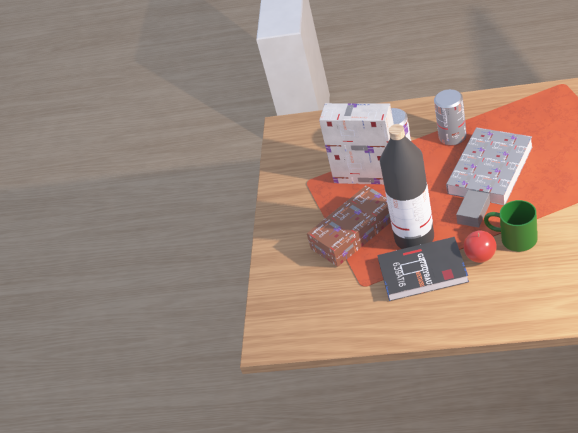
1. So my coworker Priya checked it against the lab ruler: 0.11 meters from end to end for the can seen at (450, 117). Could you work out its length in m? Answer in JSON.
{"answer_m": 0.11}
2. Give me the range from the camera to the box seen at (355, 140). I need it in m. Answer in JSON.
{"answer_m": 1.88}
